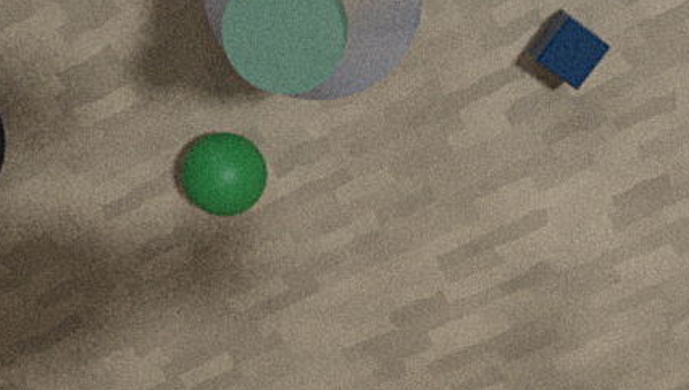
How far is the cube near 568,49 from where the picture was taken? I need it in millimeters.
approximately 402mm

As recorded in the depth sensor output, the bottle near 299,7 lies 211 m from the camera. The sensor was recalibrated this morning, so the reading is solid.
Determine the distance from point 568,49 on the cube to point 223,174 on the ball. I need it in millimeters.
approximately 176mm

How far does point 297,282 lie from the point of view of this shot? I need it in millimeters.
approximately 487mm

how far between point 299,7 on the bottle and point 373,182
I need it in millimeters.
approximately 256mm

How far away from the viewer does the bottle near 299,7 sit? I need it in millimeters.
211 m can't be right. It looks like about 211mm.

